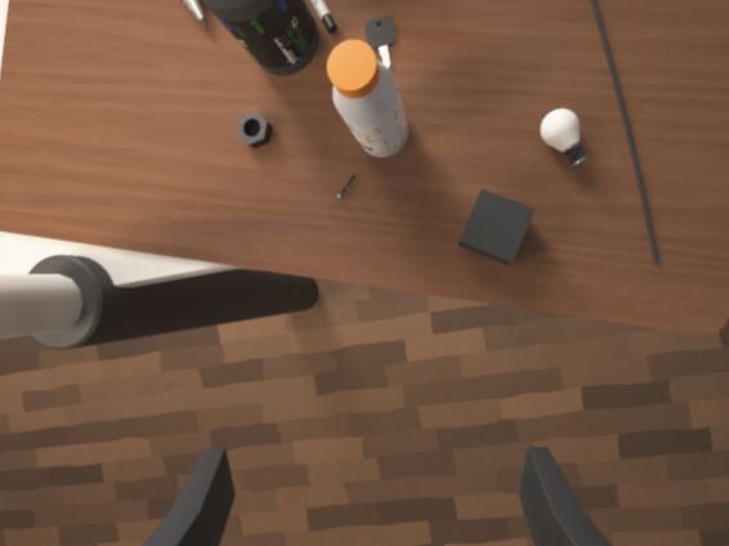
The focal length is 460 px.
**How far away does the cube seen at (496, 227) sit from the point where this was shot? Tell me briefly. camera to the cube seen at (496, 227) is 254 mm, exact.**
The cube seen at (496, 227) is at a depth of 254 mm.

